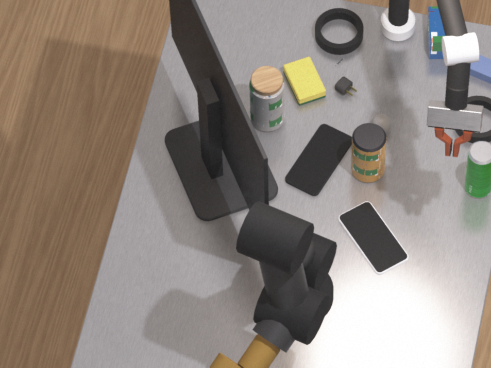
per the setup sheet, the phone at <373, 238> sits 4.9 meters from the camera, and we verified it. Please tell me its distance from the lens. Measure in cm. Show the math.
Distance = 490.0 cm (as stated)
No estimate is needed, so the answer is 490.0 cm.
